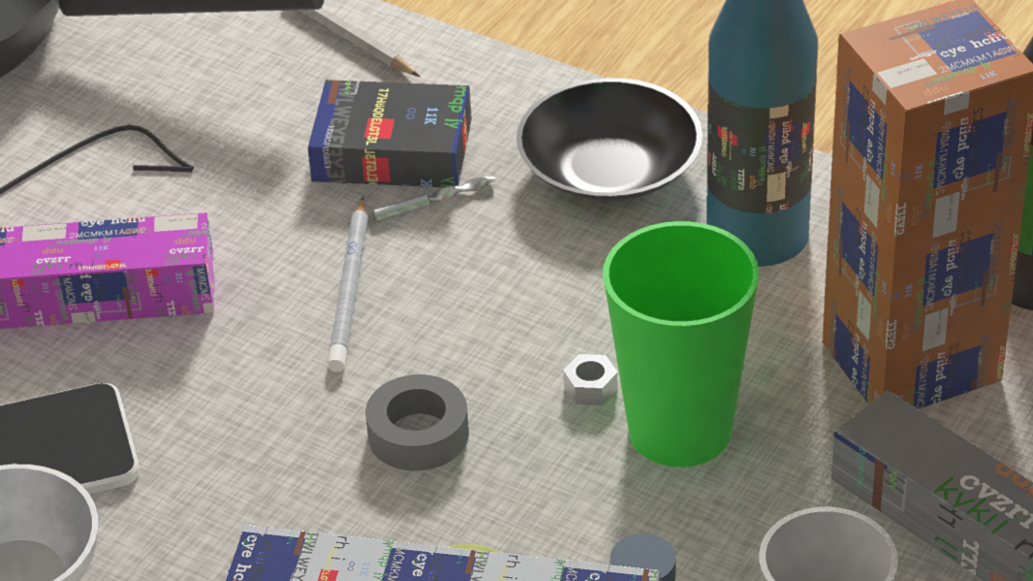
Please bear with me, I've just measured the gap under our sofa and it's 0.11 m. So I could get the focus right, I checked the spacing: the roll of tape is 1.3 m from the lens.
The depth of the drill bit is 1.4 m.
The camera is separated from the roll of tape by 1.3 m.
